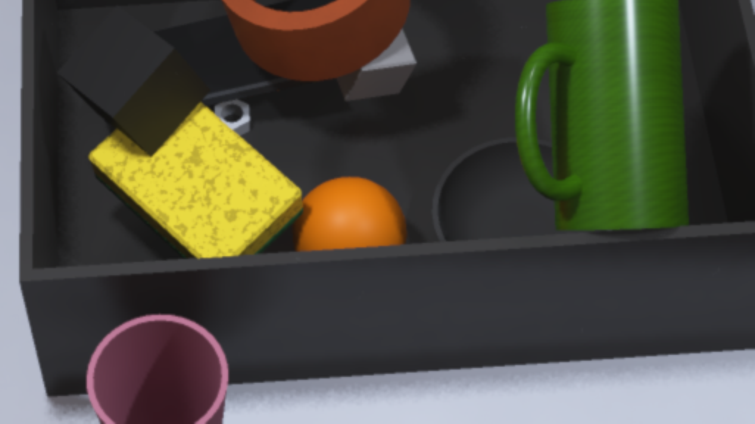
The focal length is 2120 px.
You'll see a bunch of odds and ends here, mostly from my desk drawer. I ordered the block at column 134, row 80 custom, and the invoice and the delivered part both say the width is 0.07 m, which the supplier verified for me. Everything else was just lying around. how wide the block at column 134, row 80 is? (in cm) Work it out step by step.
Physical span = 7.0 cm (from the question)
So the width is 7.0 cm.
